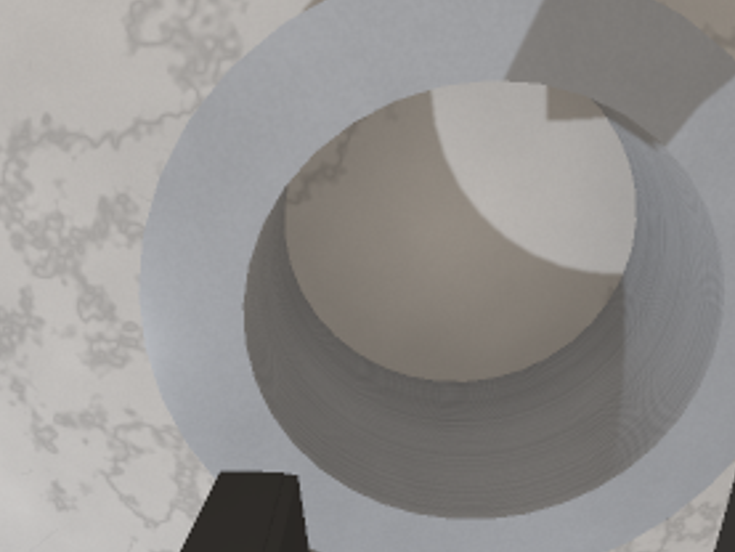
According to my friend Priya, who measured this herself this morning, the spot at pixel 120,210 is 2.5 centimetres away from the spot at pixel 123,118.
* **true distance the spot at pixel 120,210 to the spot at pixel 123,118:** 2.5 centimetres
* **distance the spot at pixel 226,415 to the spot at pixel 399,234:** 7 centimetres
